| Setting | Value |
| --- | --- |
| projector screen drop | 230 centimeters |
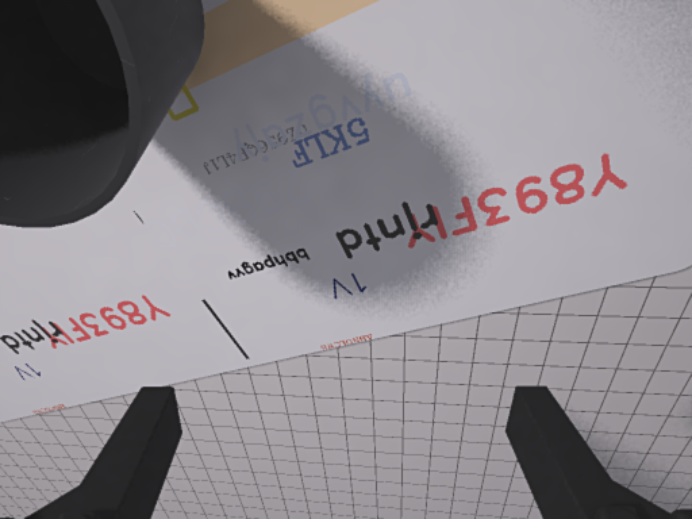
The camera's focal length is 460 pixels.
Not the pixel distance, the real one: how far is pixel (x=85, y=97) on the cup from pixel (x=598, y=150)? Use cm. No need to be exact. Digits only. 20
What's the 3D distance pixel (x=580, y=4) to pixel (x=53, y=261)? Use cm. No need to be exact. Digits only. 27
